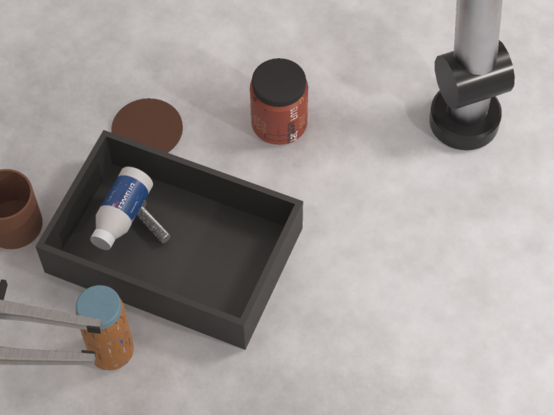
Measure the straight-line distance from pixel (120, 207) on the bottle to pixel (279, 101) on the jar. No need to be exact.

0.3 m

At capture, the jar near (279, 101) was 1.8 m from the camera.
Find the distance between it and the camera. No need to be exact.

1.8 m

